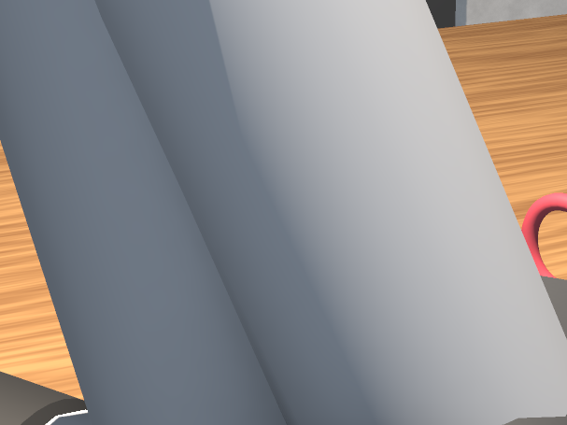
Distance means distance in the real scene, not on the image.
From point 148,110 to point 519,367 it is 3.1 in.
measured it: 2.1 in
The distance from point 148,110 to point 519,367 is 2.1 in.
